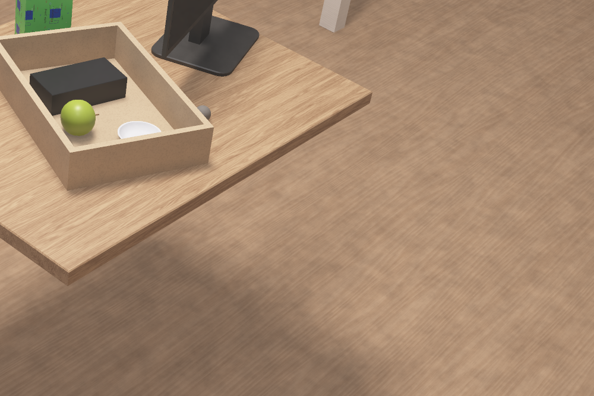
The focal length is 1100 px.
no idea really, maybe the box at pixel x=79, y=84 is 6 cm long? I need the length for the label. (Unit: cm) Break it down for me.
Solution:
Depth: about 196.7 cm
Endpoints: (37, 95), (124, 76)
Span in pixels = sqrt((124 - 37)^2 + (95 - 76)^2) = 89 px
Physical span = depth * span in pixels / focal length = 196.7 * 89 / 1100 = 15.9 cm
